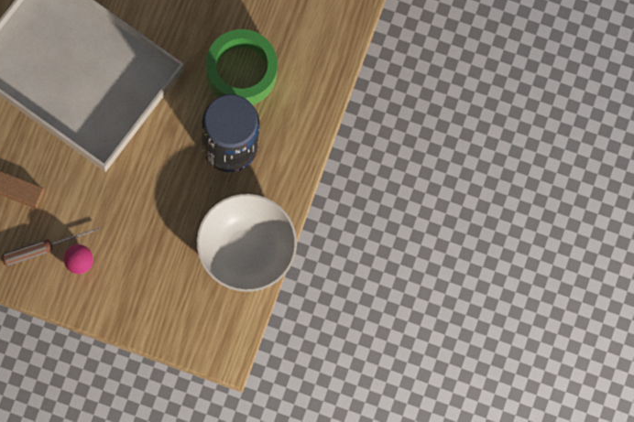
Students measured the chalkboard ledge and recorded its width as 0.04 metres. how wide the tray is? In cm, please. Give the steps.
Distance from the camera ≈ 434.0 cm
Edges: (3, 16), (145, 118)
Size in pixels = √((145 − 3)² + (118 − 16)²) = 175 px
Focal length ≈ 2950 px
Real size = distance from the camera × size in pixels / focal length = 434.0 × 175 / 2950 = 25.7 cm
